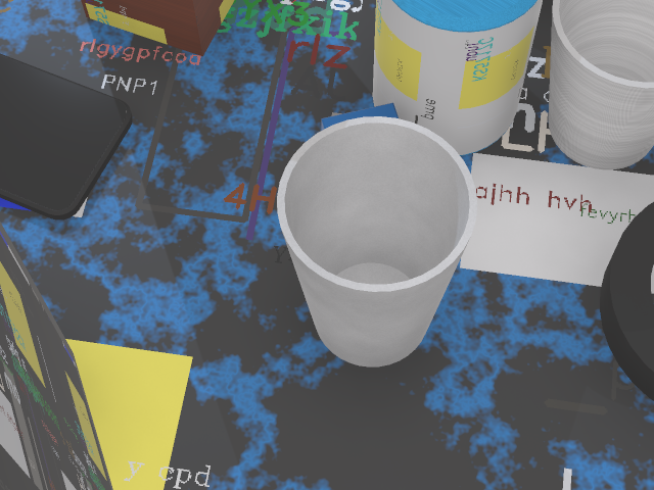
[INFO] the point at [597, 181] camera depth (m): 0.583
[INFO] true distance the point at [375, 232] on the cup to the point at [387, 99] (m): 0.072
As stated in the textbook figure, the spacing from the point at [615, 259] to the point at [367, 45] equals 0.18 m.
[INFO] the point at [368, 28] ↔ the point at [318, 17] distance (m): 0.028
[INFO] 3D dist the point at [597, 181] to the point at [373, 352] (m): 0.154
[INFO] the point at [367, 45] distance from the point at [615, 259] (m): 0.18
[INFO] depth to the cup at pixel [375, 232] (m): 0.543
